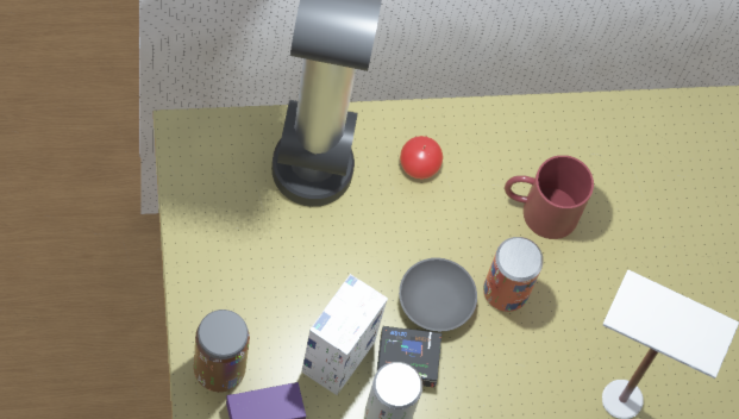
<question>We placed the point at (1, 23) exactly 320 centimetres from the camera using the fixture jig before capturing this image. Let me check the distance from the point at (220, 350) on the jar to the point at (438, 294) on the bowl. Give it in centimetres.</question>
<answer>30 centimetres.</answer>
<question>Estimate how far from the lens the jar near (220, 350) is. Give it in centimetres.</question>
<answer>225 centimetres.</answer>
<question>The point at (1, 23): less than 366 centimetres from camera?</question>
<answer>Yes.</answer>
